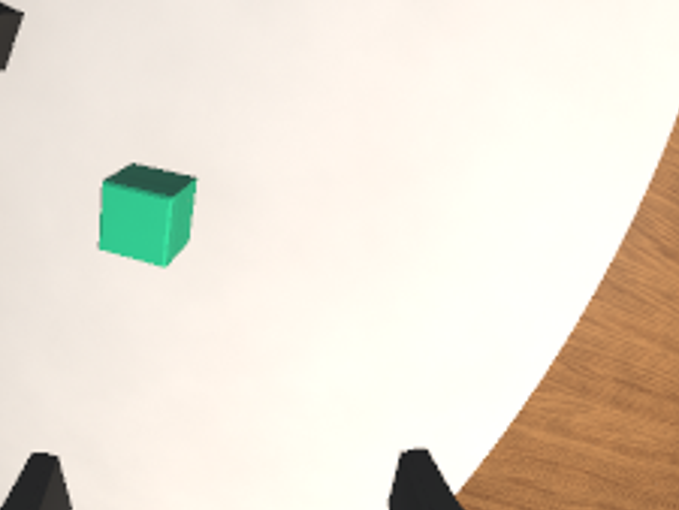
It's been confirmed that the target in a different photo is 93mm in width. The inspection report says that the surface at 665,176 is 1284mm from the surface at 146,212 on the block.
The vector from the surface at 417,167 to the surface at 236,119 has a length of 98mm.
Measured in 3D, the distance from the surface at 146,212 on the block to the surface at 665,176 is 1284mm.
